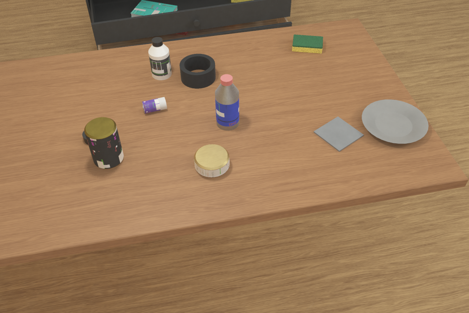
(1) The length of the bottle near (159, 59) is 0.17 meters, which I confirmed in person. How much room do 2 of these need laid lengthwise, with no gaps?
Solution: 0.34 meters
